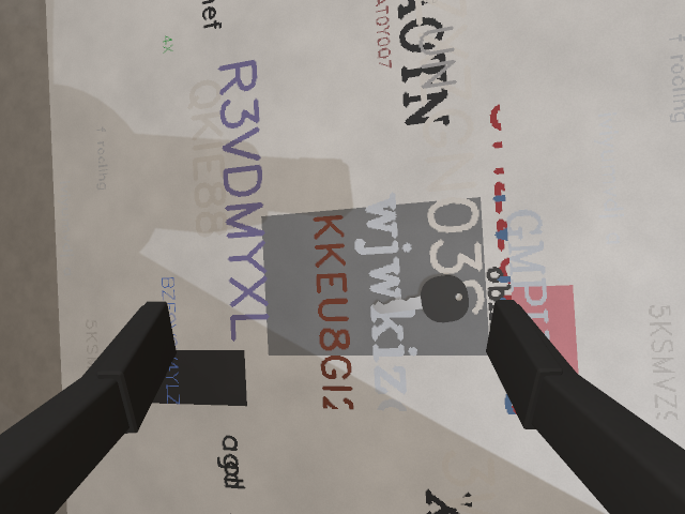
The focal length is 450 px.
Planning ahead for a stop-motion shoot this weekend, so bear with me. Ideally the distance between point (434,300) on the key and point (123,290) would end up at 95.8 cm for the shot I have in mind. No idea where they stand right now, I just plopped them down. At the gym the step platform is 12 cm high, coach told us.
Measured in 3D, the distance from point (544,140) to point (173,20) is 24.1 cm.
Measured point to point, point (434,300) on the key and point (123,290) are 20.4 cm apart.
